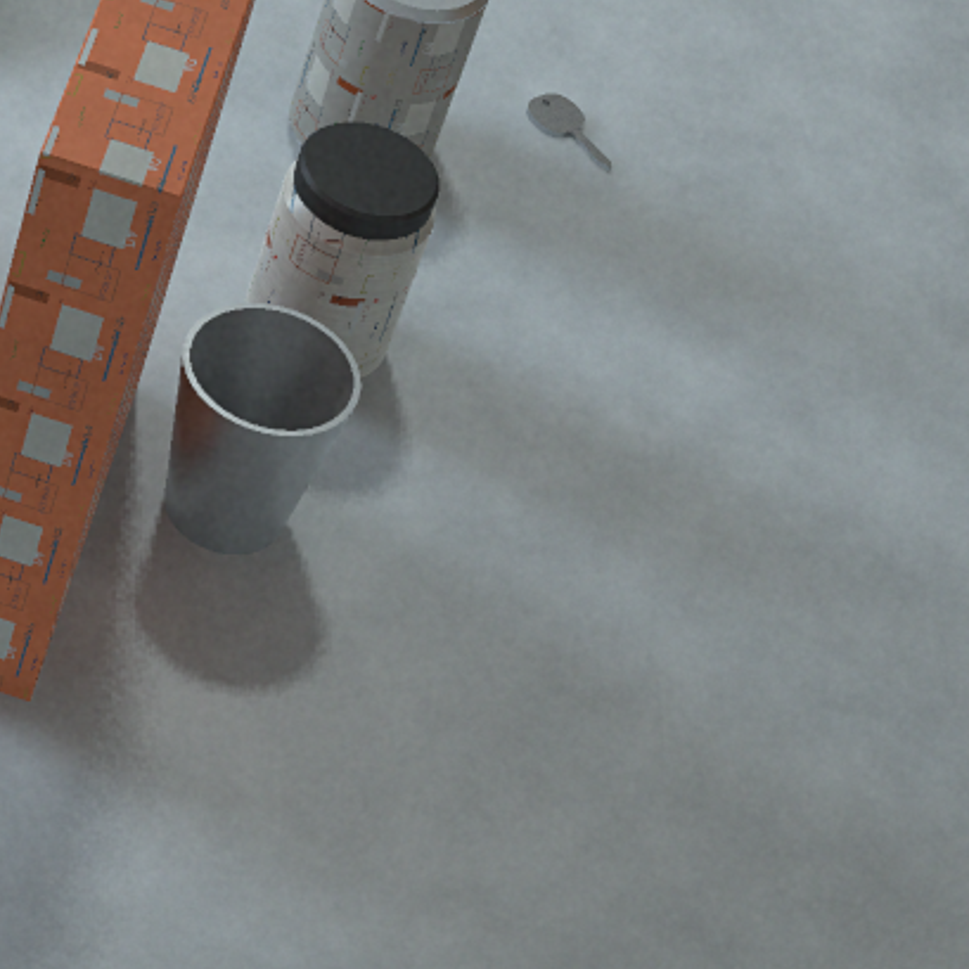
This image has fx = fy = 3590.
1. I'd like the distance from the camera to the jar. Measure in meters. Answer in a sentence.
The jar sits 1.58 m from the camera.
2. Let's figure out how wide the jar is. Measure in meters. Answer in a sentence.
The width of the jar is 0.07 m.
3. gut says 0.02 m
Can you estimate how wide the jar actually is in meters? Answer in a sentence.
The width across the jar works out to 0.07 m.
